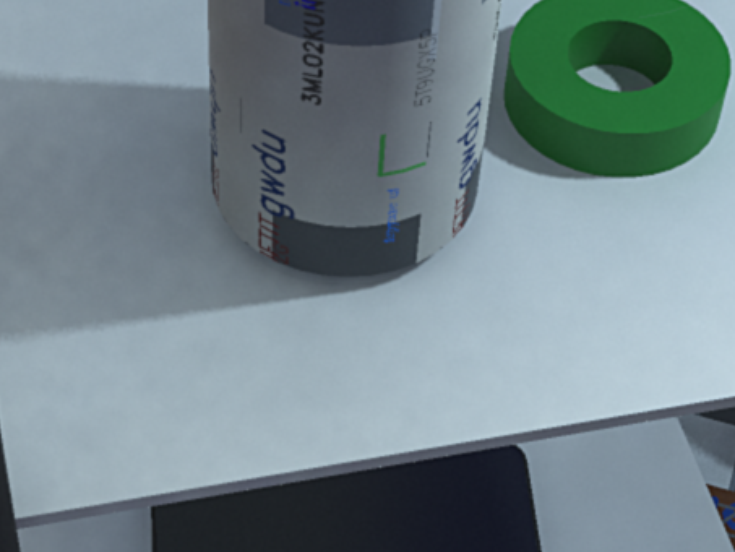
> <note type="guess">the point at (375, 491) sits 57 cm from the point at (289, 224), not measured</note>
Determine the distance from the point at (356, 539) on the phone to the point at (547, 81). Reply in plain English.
About 27.4 cm apart.
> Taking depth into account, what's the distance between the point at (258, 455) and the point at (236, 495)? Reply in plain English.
Looks like 29.7 cm.
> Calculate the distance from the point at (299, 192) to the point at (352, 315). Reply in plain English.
Close to 4.4 cm.
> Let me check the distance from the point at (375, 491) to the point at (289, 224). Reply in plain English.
They're about 29.5 cm apart.
